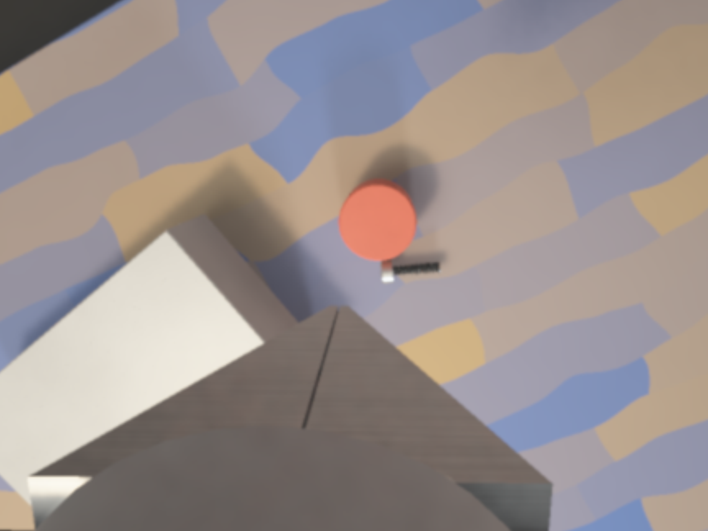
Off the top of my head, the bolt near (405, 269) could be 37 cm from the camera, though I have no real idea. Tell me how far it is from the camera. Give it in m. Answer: 0.307
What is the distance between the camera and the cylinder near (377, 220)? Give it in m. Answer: 0.275
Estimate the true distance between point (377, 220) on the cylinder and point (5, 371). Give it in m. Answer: 0.237
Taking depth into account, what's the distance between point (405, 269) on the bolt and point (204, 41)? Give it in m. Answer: 0.195
